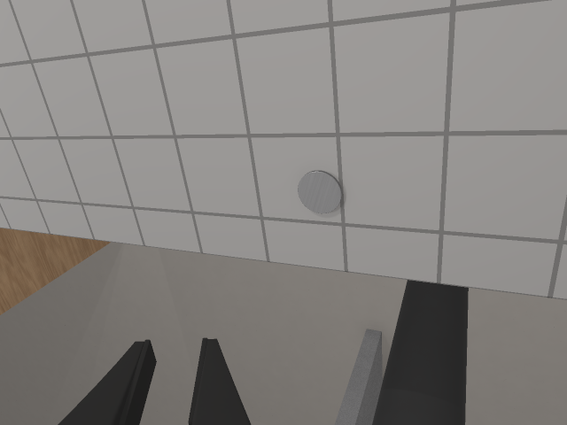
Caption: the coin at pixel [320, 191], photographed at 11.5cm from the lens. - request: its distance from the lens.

11.5cm

